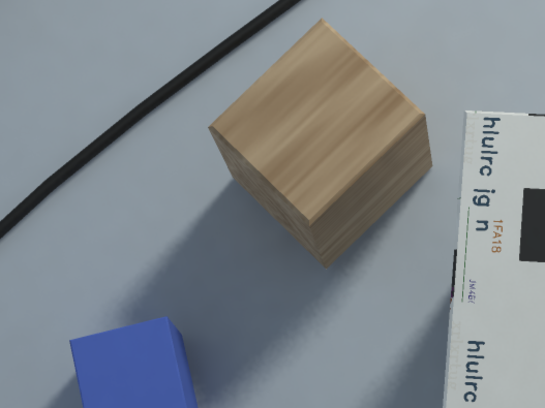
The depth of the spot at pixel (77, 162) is 68.9 cm.
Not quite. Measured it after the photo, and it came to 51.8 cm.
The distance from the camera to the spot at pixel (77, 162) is 51.8 cm.
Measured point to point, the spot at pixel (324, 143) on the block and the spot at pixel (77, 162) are 7.8 cm apart.
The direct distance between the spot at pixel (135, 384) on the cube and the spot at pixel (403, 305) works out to 6.9 cm.
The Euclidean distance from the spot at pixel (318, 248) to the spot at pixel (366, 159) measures 3 cm.
